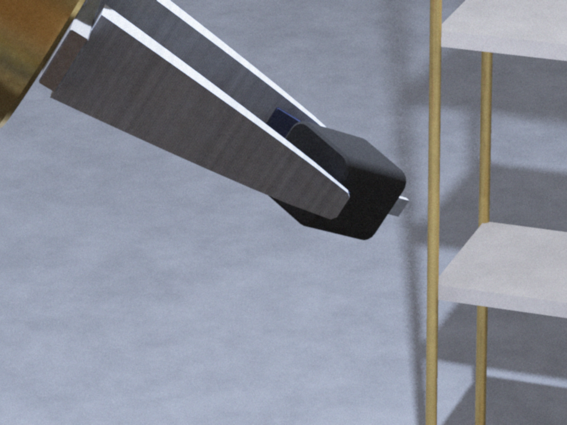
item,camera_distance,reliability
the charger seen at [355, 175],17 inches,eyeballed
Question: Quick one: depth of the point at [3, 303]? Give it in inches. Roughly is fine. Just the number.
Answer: 133

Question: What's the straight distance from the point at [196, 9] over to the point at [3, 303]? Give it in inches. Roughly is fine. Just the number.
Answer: 41

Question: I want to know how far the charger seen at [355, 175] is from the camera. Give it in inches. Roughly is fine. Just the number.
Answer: 36

